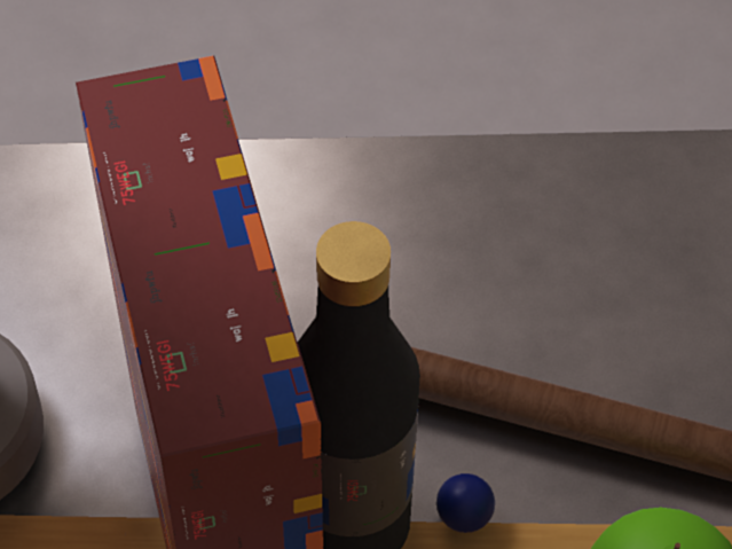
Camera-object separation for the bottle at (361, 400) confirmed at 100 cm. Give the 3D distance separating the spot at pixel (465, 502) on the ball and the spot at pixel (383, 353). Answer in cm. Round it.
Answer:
20
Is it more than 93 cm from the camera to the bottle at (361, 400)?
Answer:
Yep.
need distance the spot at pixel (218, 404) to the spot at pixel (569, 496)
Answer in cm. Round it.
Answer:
42
